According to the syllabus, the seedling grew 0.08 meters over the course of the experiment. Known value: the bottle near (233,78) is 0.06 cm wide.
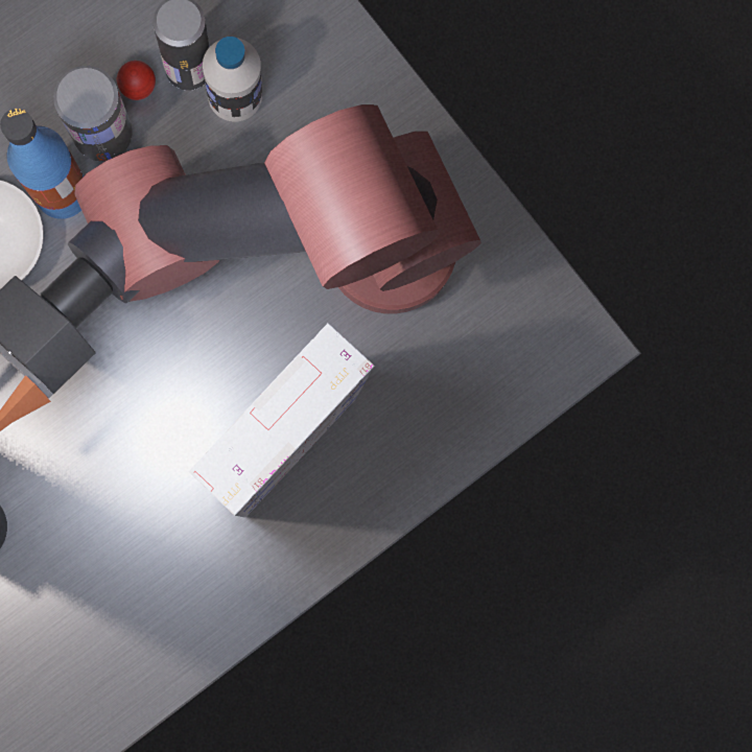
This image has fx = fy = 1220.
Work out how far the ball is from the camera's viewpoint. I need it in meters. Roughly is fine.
roughly 1.32 meters
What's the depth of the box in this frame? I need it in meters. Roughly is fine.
roughly 1.03 meters
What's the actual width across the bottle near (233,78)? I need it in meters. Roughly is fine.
It looks closer to 0.06 meters, so I'd double-check that 0.06 cm.
